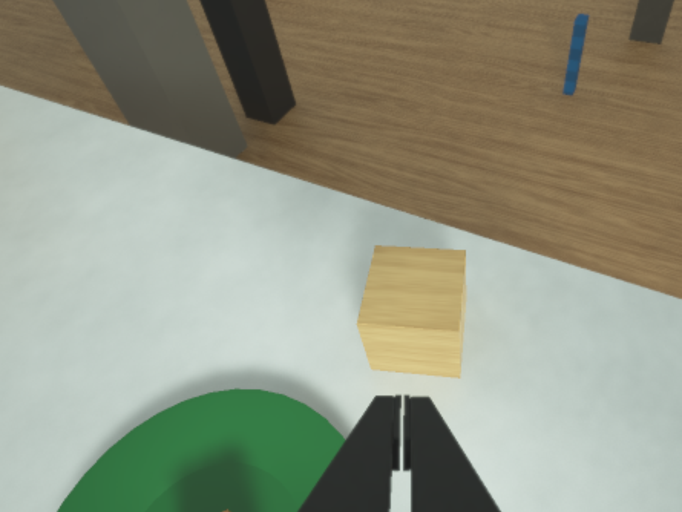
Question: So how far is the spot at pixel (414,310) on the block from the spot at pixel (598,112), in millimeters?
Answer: 1774

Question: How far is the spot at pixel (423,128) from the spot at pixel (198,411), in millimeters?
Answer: 1666

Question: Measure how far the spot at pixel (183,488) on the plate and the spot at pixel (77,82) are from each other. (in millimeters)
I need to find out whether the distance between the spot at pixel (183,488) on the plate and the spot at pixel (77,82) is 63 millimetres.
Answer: 2673

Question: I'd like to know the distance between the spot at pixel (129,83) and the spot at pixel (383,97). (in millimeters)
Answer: 910

